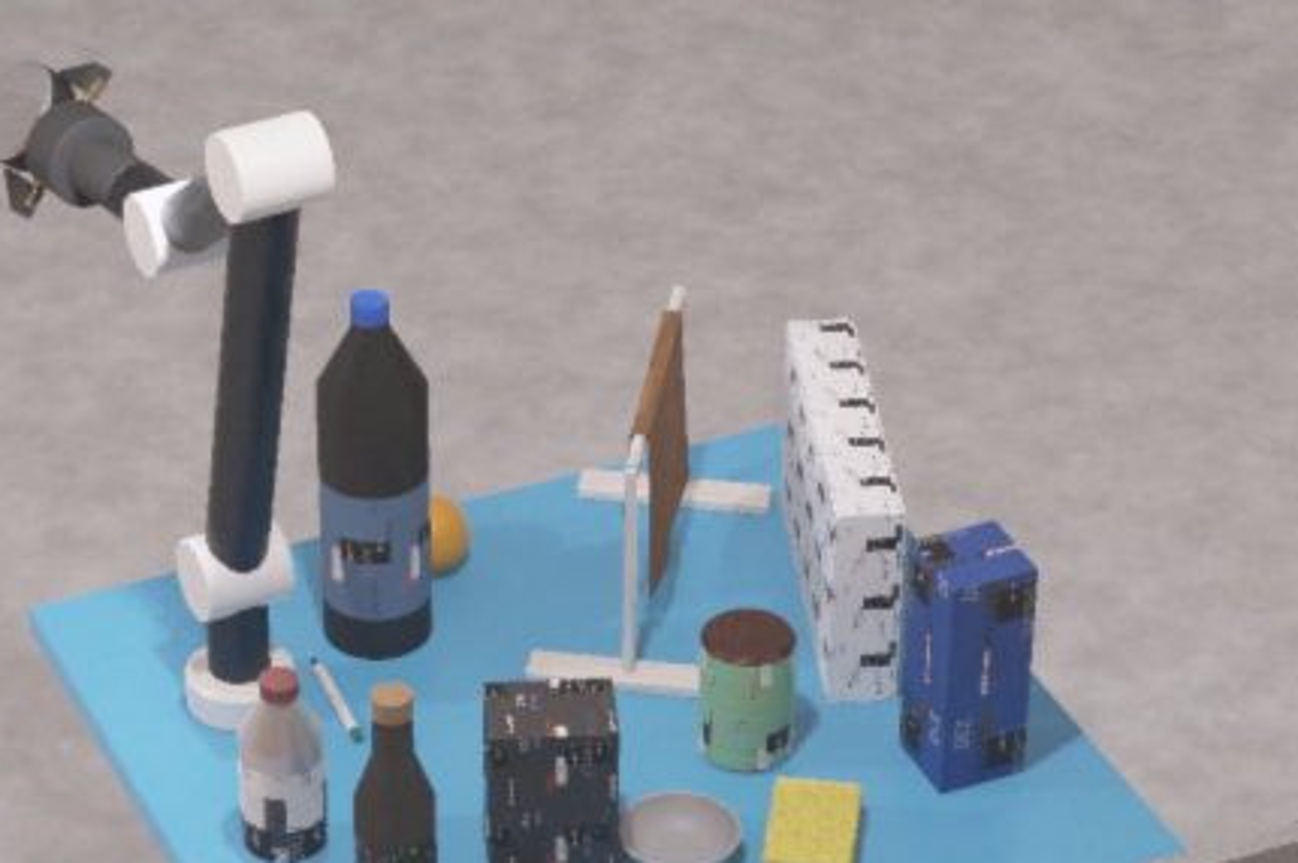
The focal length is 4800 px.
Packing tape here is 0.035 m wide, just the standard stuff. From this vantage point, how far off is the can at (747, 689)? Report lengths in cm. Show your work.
Actual size ~ 12.6 cm
Endpoints: (743, 771), (750, 608)
Size in pixels = sqrt((750 - 743)**2 + (771 - 608)**2) = 163 px
Distance = focal length * actual size / size in pixels = 4800 * 12.6 / 163 = 371.0 cm
